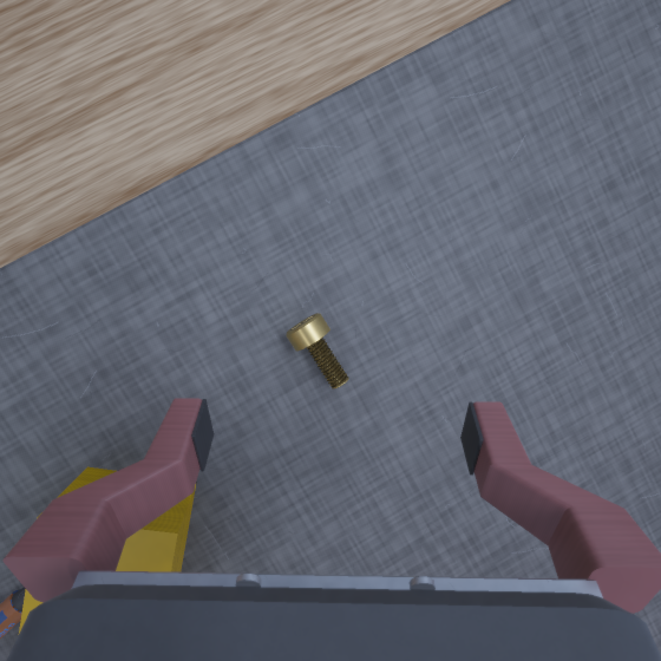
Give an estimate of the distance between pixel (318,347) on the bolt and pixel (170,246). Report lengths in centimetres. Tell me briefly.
My estimate is 10cm.
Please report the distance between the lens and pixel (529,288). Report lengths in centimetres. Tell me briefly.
29cm.
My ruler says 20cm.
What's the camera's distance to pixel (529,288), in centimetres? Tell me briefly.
The depth is 20cm.
